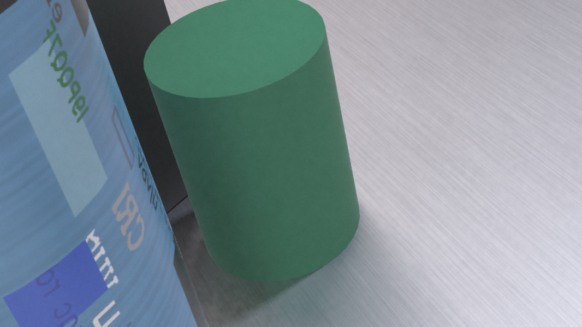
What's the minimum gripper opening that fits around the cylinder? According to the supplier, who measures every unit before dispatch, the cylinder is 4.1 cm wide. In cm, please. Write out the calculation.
Actual size = 4.1 cm (given)
No estimate is needed, so the answer is 4.1 cm.
